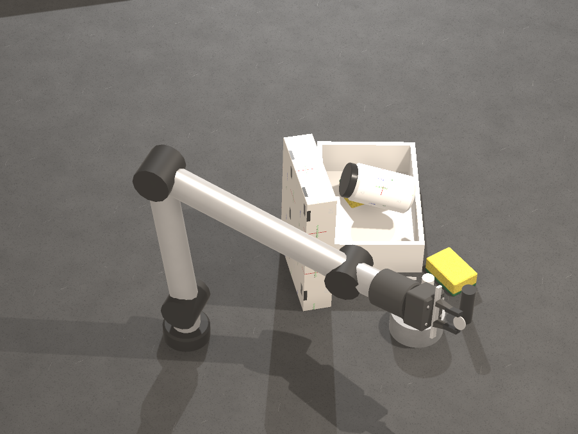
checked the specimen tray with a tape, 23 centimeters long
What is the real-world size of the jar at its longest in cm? 15 centimeters
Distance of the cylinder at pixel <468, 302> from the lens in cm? 318 centimeters
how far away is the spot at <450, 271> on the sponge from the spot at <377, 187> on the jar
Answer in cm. 22 centimeters
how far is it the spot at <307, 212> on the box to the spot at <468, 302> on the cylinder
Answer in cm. 36 centimeters
